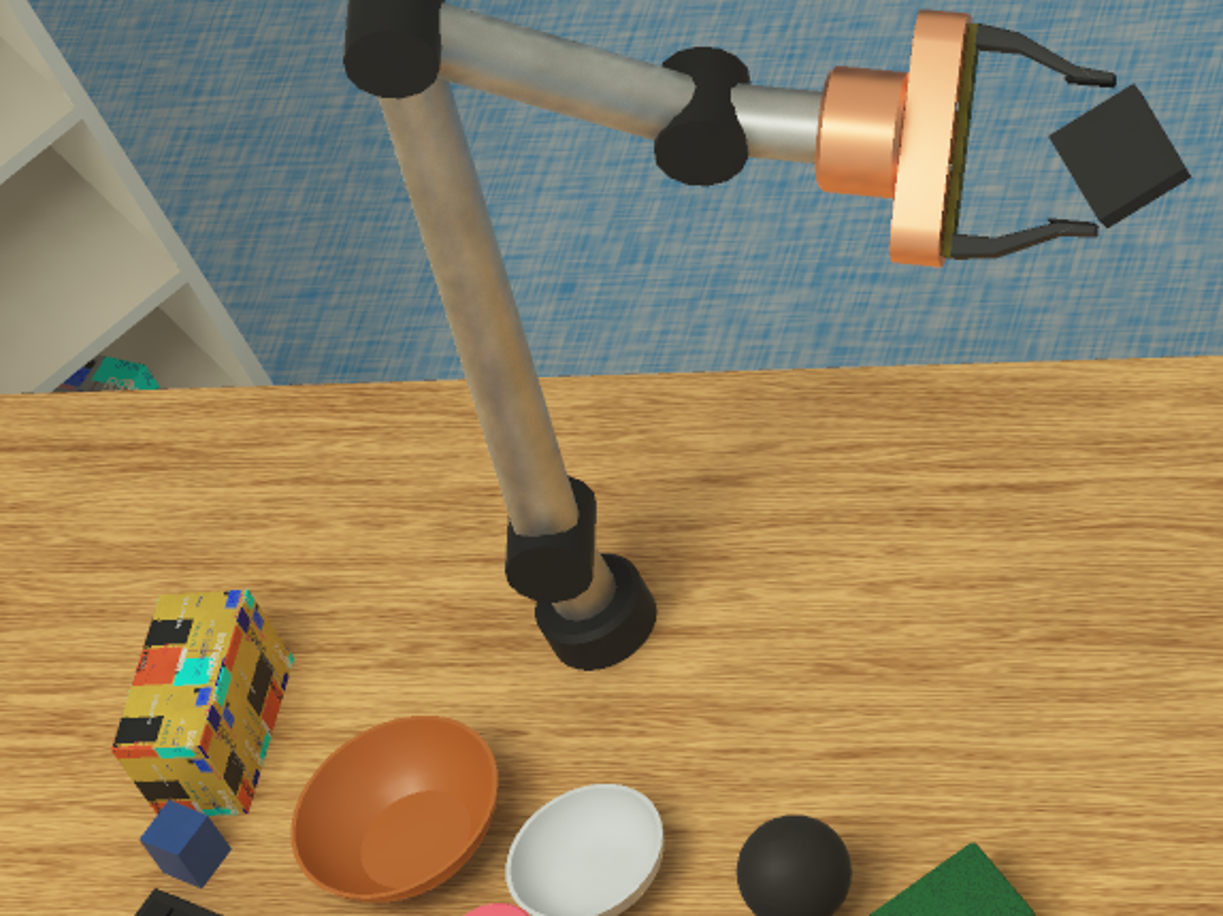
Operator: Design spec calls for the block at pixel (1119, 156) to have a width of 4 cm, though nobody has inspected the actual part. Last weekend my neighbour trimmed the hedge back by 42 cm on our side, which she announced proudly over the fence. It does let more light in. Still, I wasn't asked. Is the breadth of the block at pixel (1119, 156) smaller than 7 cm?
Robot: Yep.
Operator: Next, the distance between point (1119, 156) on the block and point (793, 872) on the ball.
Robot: 45 cm.
